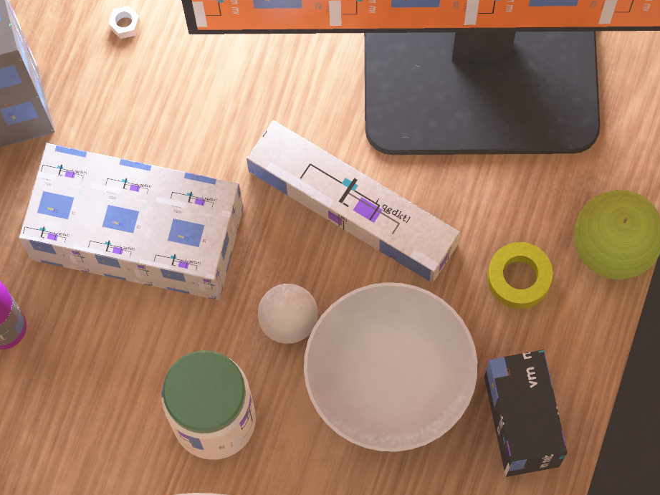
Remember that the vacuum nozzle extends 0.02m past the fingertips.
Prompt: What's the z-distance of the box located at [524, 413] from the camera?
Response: 1.57m

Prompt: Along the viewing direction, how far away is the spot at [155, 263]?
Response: 1.62m

